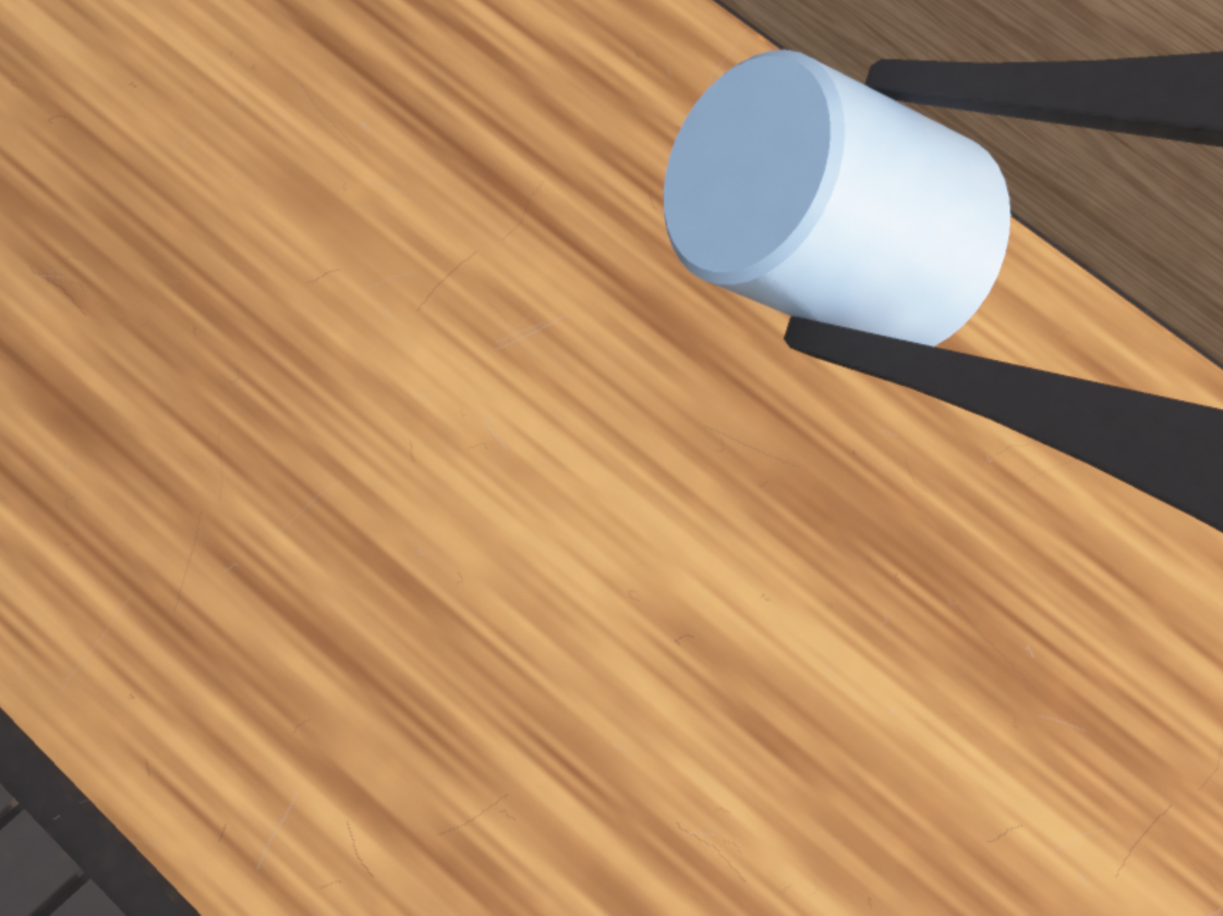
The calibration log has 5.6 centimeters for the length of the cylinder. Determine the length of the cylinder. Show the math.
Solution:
True size = 5.6 cm, as given
No estimate is needed, so the answer is 5.6 cm.
